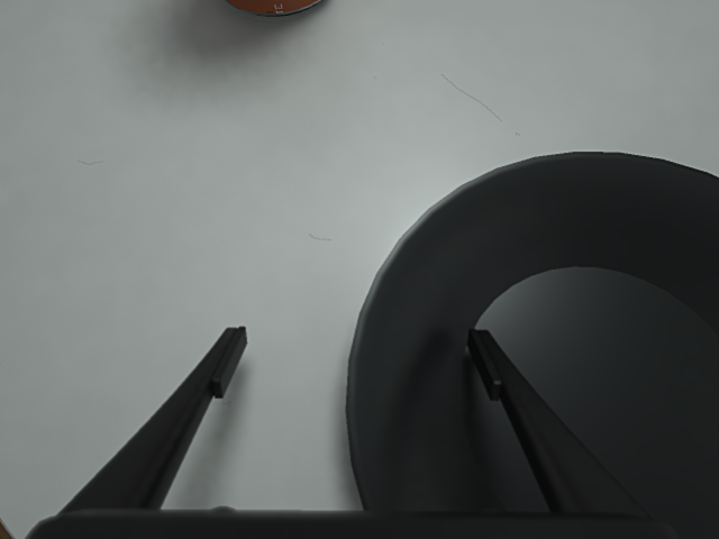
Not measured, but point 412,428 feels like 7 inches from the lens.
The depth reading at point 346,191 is 6.6 inches.
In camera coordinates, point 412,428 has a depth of 4.9 inches.
